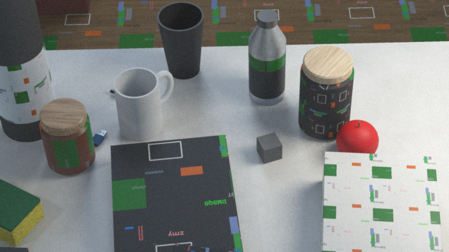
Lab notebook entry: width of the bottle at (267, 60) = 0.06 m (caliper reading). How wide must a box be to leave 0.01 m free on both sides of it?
0.08 m
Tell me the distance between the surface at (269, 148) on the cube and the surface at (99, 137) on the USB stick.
0.28 m
